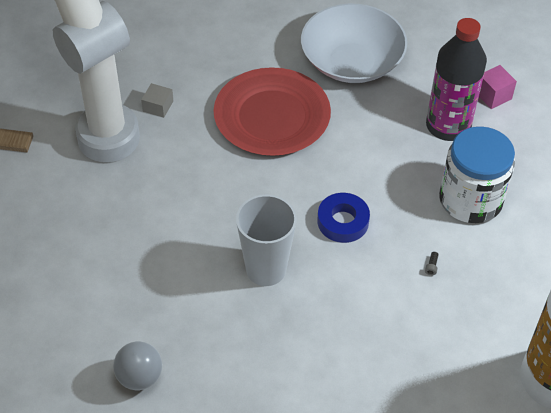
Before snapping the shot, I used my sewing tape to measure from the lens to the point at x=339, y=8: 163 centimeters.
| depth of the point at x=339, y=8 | 163 centimeters |
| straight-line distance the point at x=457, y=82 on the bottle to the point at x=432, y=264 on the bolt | 24 centimeters |
